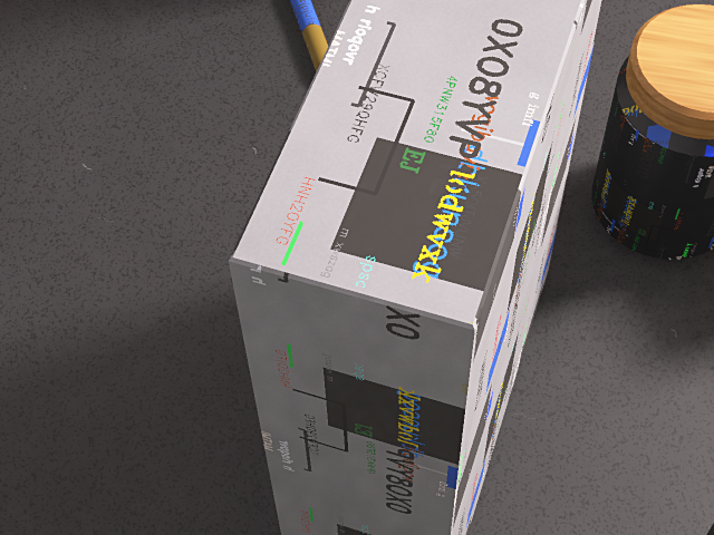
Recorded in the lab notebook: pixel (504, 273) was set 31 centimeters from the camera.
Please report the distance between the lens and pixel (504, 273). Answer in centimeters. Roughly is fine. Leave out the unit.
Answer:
31
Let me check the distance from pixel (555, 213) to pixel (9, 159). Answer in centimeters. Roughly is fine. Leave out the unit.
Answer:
25
